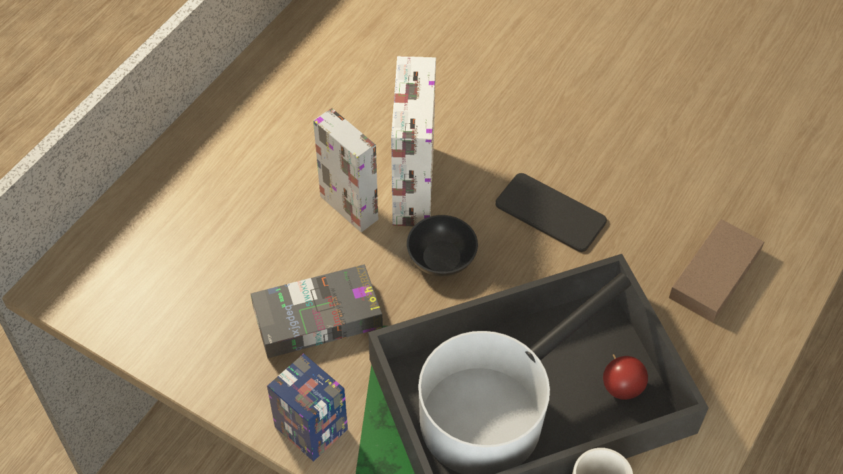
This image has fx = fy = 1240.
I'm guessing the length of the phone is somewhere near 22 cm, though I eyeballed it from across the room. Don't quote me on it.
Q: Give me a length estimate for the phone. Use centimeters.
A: 16 cm
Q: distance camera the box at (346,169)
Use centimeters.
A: 177 cm
